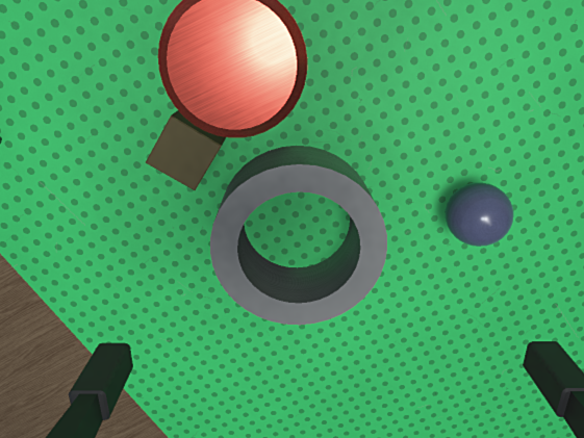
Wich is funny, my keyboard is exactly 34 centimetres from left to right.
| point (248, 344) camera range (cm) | 36.5 |
